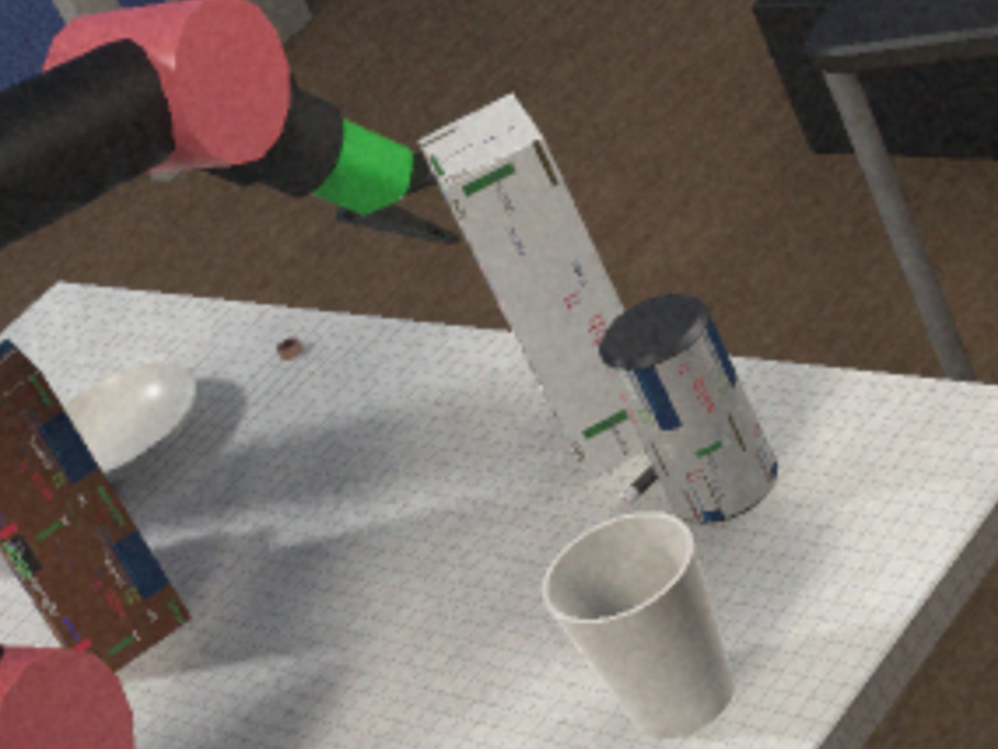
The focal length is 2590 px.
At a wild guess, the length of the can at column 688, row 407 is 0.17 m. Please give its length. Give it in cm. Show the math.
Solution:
Depth ≈ 147.0 cm
Opposite edges: (641, 303), (738, 516)
Size in pixels = √((738 - 641)² + (516 - 303)²) = 234 px
Real size = depth · size in pixels / focal length = 147.0 · 234 / 2590 = 13.3 cm
